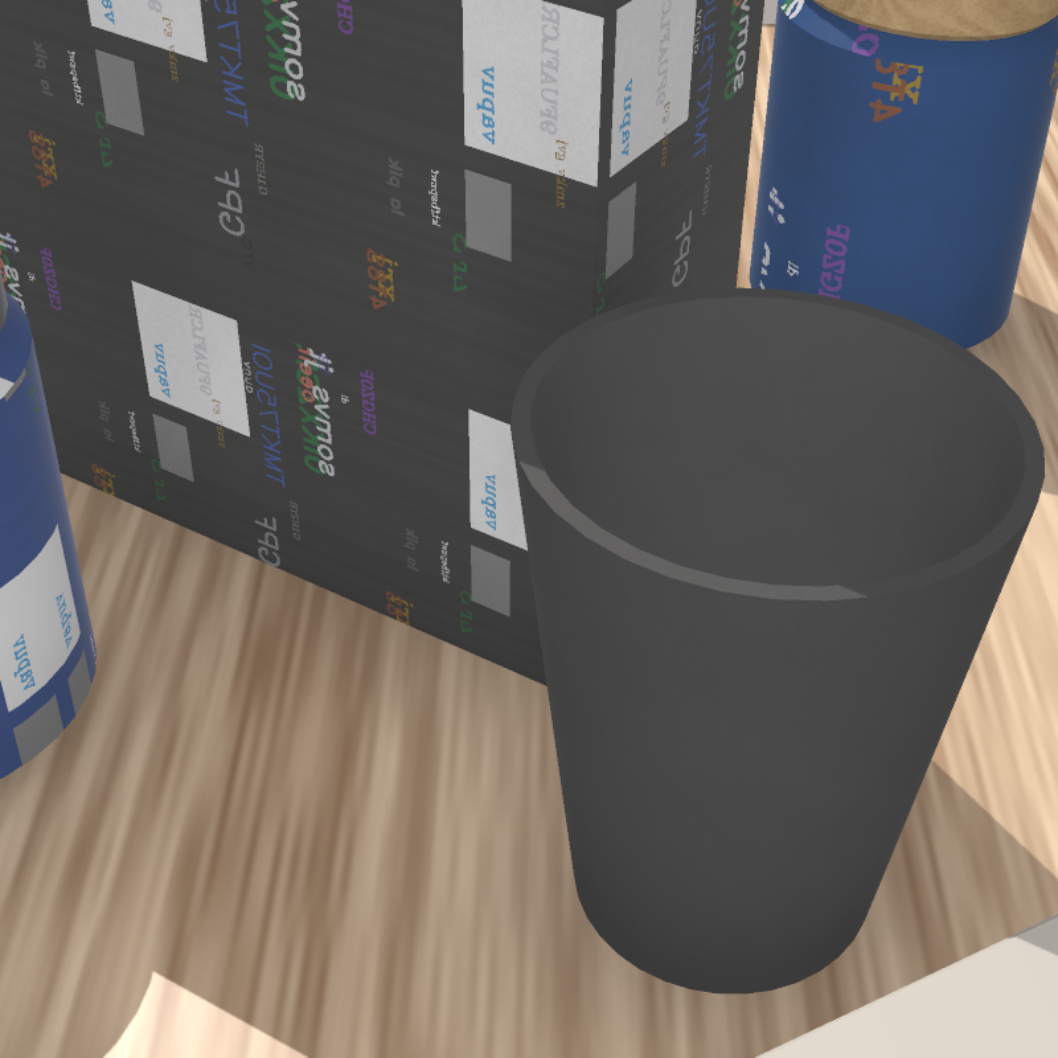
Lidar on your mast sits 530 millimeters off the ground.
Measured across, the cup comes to 73 millimeters.
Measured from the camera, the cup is 243 millimeters away.
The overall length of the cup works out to 120 millimeters.
